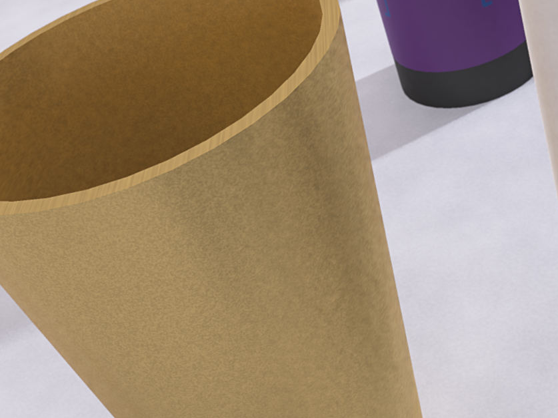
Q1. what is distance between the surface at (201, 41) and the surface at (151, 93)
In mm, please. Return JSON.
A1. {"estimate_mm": 16}

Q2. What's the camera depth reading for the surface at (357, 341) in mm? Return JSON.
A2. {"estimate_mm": 172}

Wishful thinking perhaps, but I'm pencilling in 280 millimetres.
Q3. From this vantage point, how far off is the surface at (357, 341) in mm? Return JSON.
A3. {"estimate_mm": 172}

